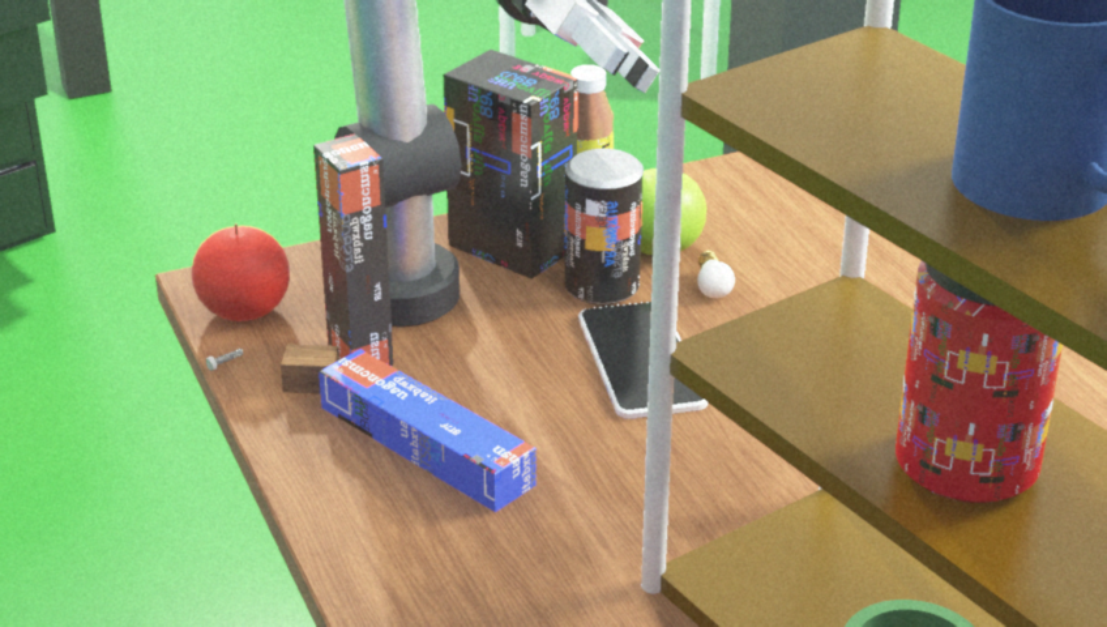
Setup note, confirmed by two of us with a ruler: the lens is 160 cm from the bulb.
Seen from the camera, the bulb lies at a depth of 160 cm.
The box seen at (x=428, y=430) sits 139.8 cm from the camera.
